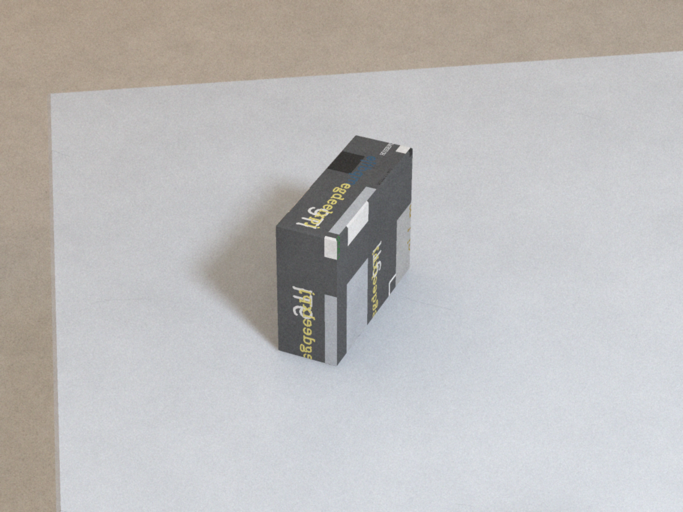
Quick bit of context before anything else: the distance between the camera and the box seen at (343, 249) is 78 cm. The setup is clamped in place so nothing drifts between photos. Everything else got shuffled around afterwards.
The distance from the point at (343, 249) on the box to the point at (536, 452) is 11.9 cm.
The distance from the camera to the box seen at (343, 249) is 78 cm.
